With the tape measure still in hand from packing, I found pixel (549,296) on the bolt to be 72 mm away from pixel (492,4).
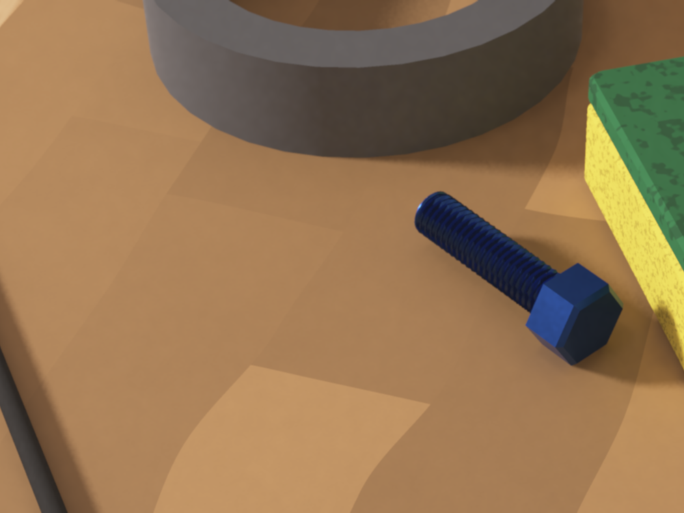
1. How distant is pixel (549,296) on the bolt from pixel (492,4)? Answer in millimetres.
72 mm.
